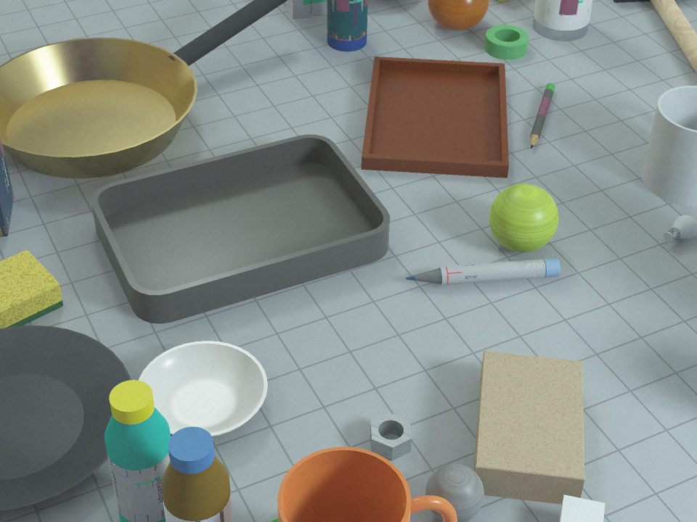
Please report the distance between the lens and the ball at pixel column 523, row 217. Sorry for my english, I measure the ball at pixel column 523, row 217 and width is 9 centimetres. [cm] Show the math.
True size = 9.0 cm (from the question)
Edges: (499, 241), (547, 193)
Apparent size = sqrt((547 - 499)**2 + (241 - 193)**2) = 68 px
Focal length ~ 1150 px
Distance = focal length * true size / apparent size = 1150 * 9.0 / 68 = 152.2 cm
